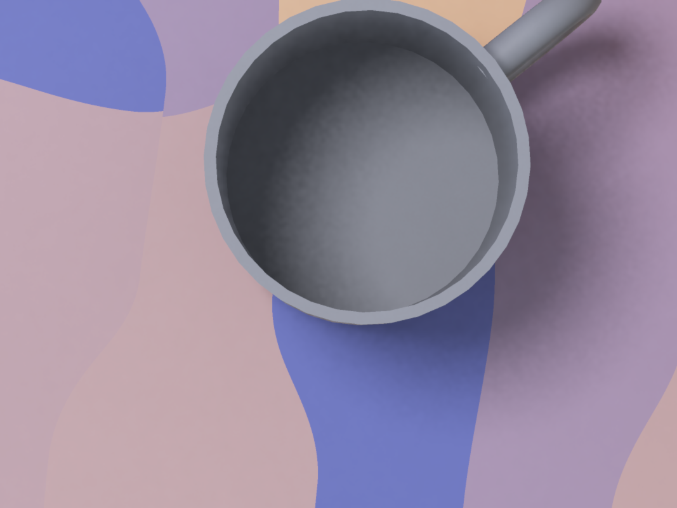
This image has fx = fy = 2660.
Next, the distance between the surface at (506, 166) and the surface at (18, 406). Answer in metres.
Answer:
0.151 m
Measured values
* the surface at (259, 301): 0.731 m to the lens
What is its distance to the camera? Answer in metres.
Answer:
0.731 m
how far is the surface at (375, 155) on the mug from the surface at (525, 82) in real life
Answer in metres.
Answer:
0.046 m
